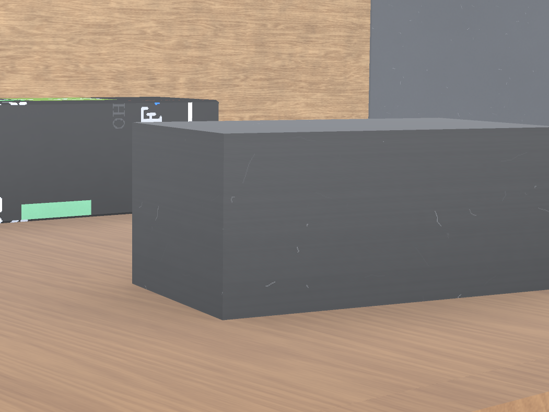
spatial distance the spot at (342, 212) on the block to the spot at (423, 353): 2.1 inches
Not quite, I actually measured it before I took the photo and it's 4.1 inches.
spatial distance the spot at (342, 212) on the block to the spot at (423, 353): 4.1 inches
